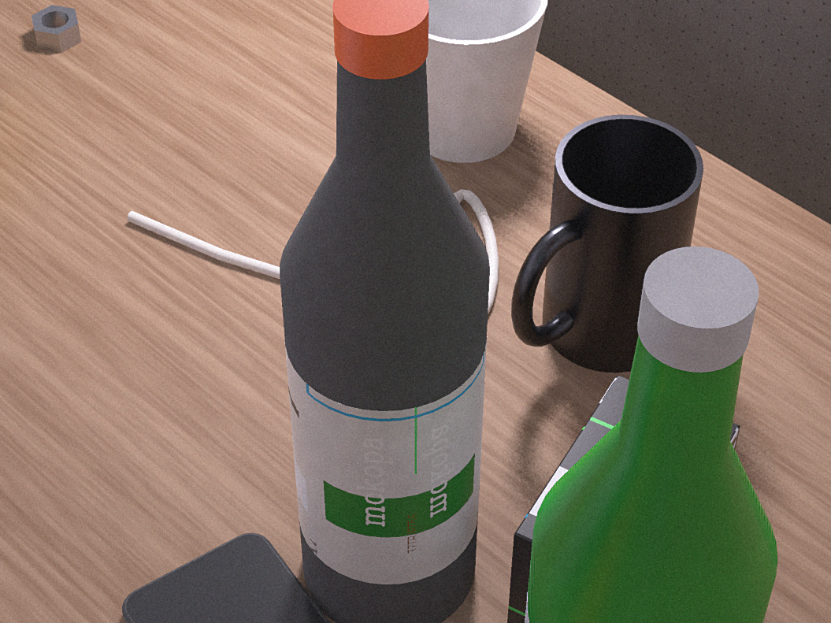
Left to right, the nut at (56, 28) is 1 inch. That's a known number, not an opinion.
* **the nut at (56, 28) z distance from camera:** 39 inches
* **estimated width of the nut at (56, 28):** 1 inch
